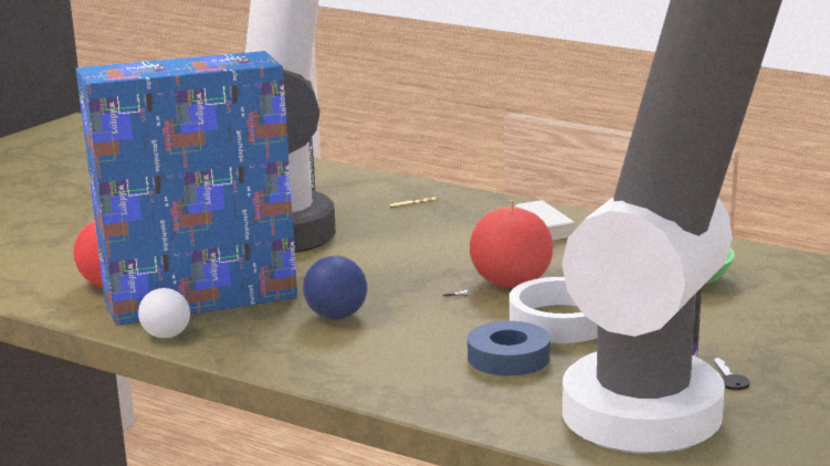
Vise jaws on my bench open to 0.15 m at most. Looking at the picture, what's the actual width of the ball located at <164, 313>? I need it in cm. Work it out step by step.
Depth ~ 128.9 cm
Opposite edges: (138, 313), (189, 313)
Size in the image = 189 - 138 = 51 px
Focal length ~ 1520 px
True size = depth * size in the image / focal length = 128.9 * 51 / 1520 = 4.3 cm
